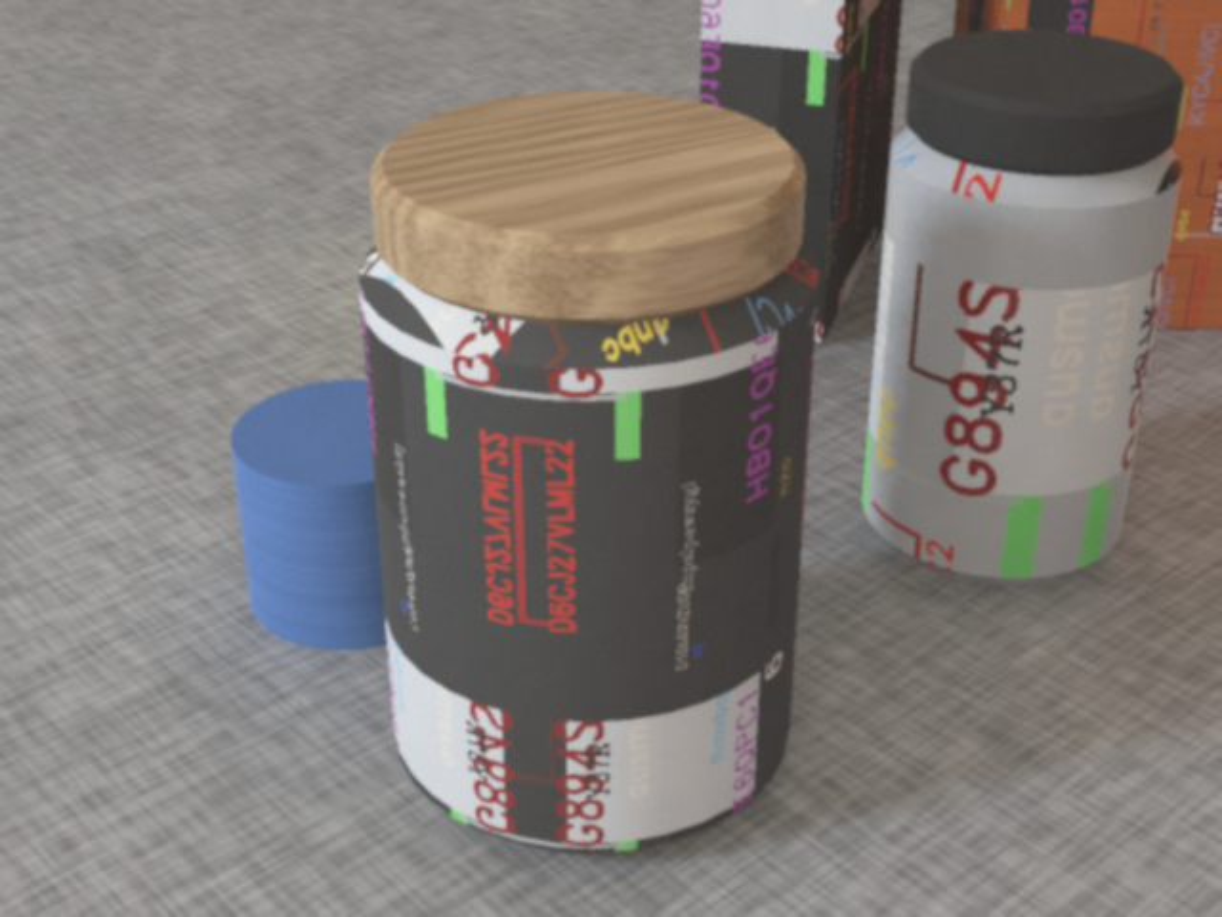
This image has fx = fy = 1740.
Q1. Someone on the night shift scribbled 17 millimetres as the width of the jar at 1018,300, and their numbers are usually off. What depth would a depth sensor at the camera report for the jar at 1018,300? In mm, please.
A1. 357 millimetres

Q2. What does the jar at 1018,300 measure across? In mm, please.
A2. 59 millimetres

